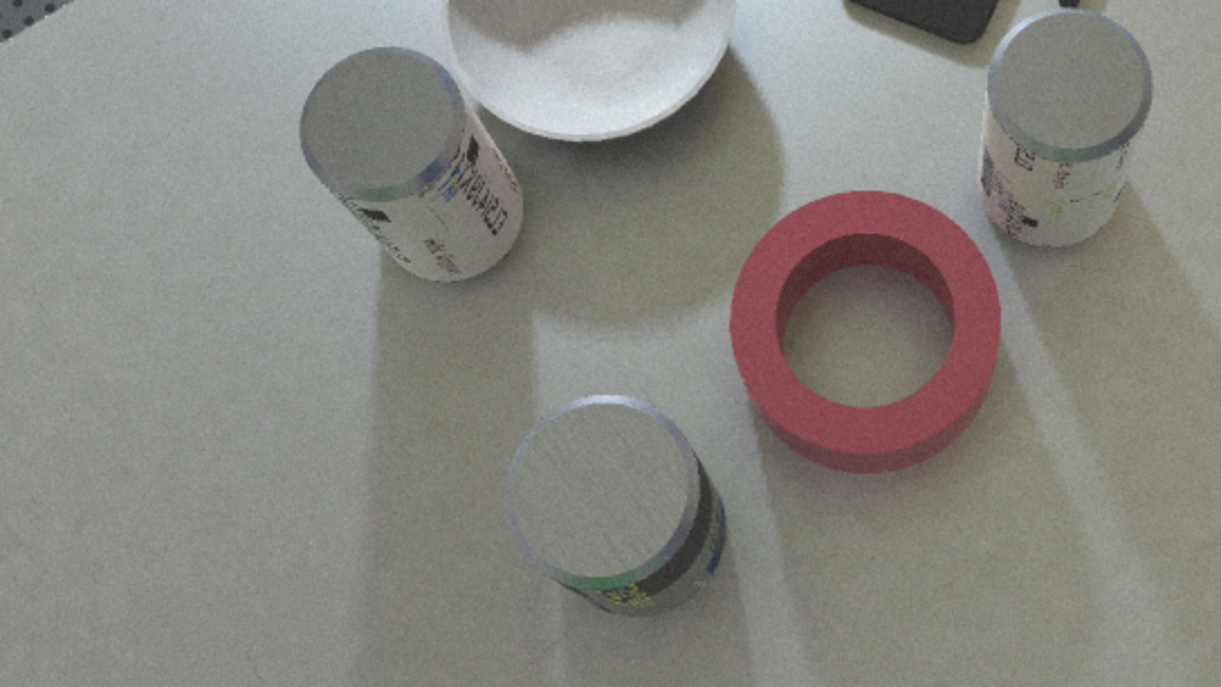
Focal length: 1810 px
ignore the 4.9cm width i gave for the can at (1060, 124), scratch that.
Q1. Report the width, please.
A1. 6.1cm.

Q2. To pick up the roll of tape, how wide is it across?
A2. 11.3cm.

